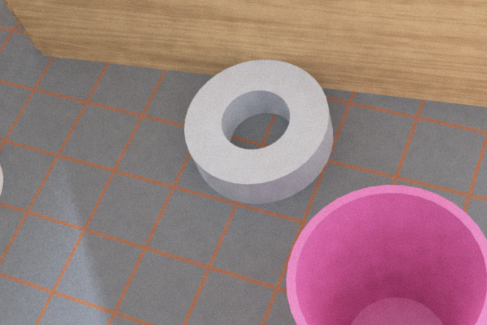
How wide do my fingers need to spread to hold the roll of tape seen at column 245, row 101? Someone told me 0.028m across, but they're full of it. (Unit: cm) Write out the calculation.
Distance from the camera ≈ 36.1 cm
Edge pixels: (195, 164), (326, 98)
Apparent size = √((326 - 195)² + (164 - 98)²) = 147 px
Focal length ≈ 800 px
True size = distance from the camera · apparent size / focal length = 36.1 · 147 / 800 = 6.6 cm
